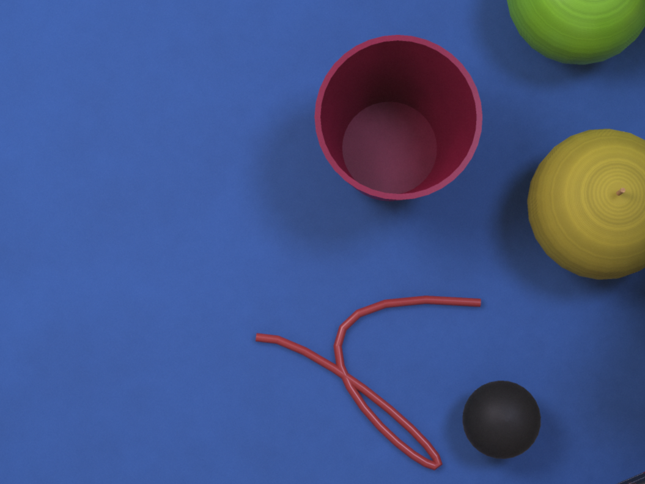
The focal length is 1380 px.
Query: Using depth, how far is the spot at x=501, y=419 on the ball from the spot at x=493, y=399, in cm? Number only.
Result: 1.2
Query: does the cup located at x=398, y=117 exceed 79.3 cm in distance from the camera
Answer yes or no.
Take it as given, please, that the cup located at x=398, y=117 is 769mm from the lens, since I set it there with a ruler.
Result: No.
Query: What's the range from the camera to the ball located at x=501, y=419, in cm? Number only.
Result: 71.2
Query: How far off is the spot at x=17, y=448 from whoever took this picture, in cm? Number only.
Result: 74.9
